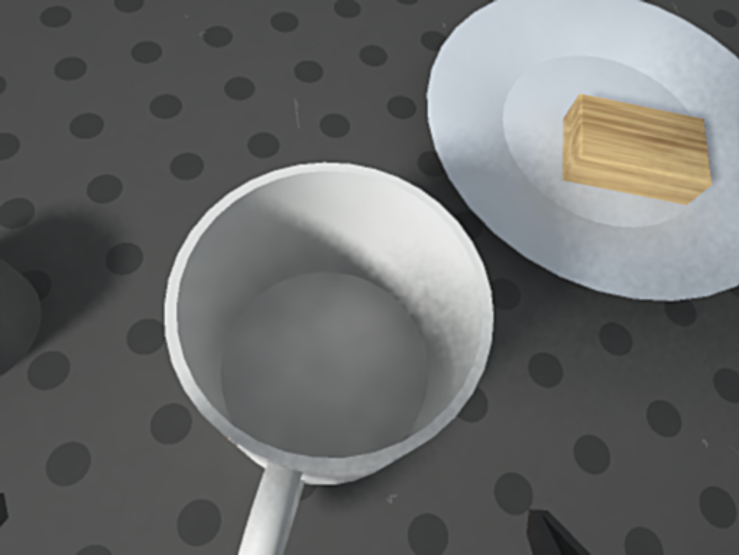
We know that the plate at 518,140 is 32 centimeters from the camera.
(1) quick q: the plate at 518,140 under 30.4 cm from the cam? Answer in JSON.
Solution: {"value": false}
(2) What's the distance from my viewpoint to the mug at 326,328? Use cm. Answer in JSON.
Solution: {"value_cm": 26.1}
